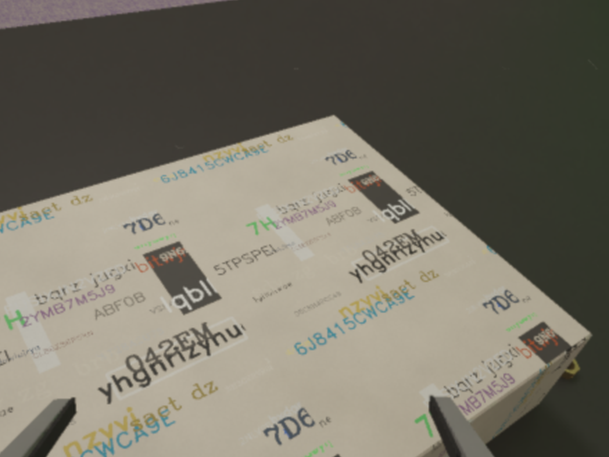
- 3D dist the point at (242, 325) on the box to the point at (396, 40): 381 millimetres
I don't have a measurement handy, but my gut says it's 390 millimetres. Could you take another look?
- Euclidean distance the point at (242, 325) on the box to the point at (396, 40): 381 millimetres
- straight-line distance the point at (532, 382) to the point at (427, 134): 234 millimetres
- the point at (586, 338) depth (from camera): 240 millimetres
